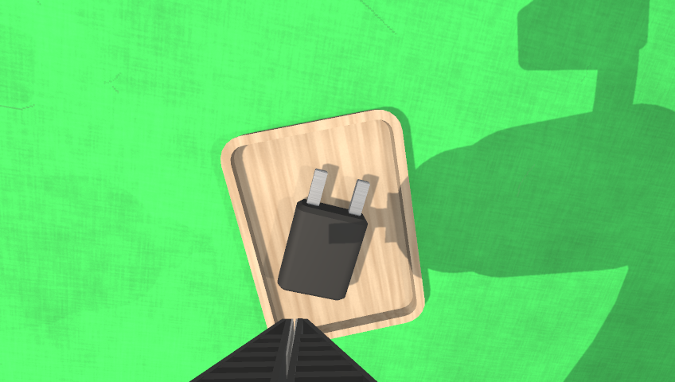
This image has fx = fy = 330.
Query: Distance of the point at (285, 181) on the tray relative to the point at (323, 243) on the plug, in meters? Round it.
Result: approx. 0.04 m
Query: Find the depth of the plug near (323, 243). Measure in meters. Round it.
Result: approx. 0.16 m
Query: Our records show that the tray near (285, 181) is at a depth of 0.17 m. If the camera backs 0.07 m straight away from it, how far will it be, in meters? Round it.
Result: 0.24 m
